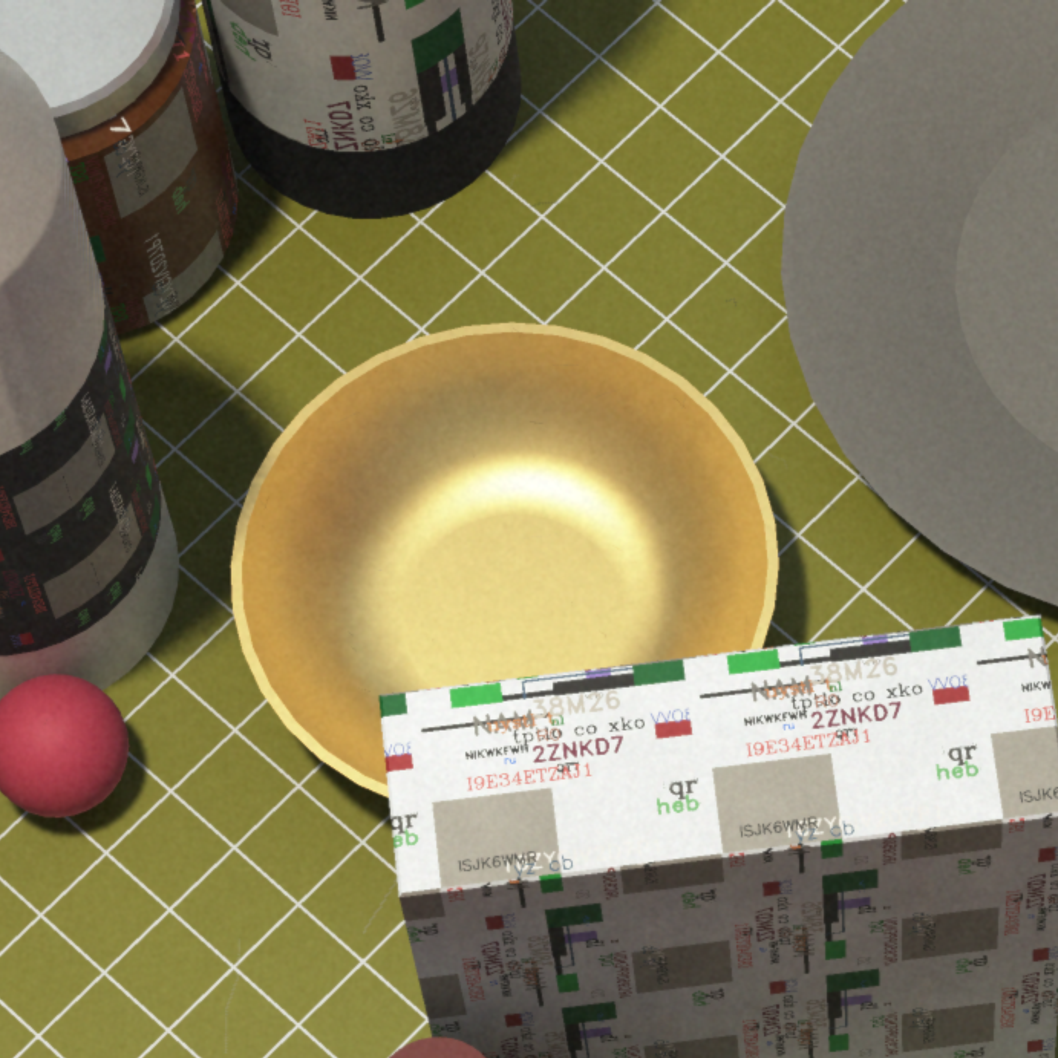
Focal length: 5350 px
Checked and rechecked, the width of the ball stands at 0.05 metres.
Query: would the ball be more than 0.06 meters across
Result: no
